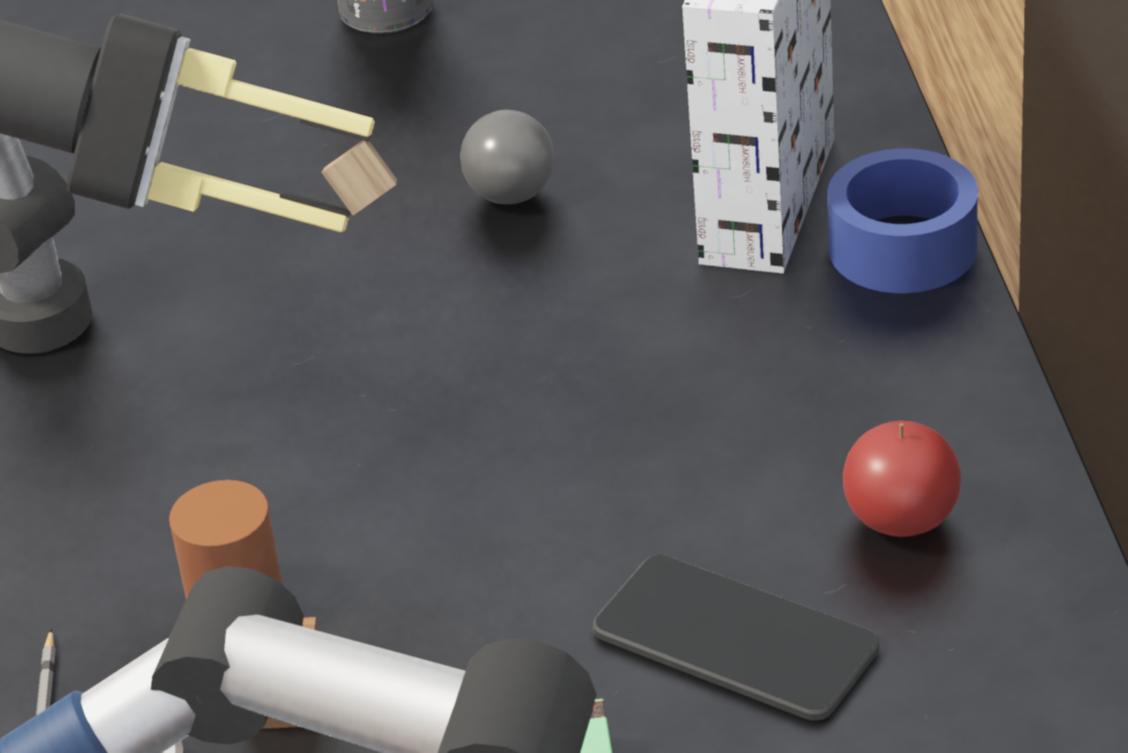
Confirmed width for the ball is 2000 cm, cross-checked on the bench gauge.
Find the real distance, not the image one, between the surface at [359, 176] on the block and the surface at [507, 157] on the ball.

Approx. 32 cm.

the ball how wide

That 2000 cm doesn't fit this picture. I'd estimate 7 cm.

